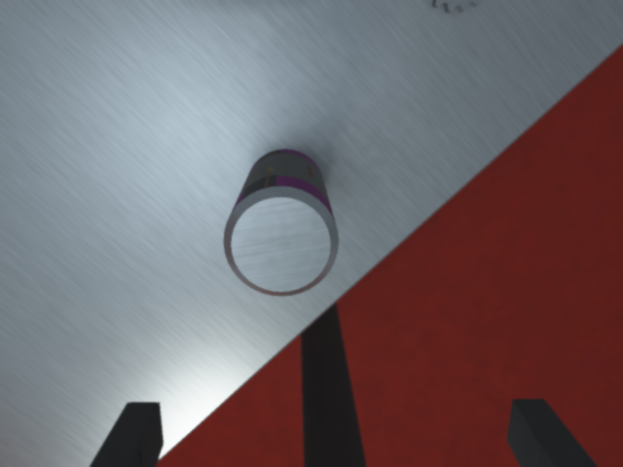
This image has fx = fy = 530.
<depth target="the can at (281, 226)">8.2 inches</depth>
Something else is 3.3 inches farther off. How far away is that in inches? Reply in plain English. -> It works out to 11.5 inches.
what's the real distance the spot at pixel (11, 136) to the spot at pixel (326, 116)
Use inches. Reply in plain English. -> It comes to 7.2 inches.
